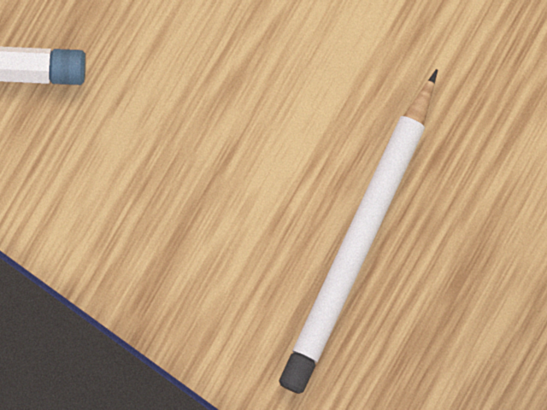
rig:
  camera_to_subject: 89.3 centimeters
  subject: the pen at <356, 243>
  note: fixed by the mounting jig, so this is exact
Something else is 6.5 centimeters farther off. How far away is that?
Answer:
95.8 centimeters
